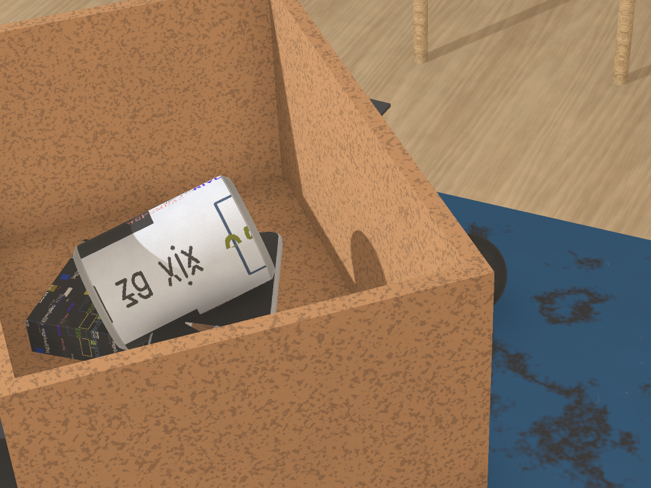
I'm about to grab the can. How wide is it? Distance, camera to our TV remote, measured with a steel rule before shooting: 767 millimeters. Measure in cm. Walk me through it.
Distance from the camera ≈ 89.8 cm
Endpoints: (147, 210), (199, 314)
Span in the image = √((199 - 147)² + (314 - 210)²) = 116 px
Focal length ≈ 1440 px
Real span = distance from the camera · span in the image / focal length = 89.8 · 116 / 1440 = 7.2 cm
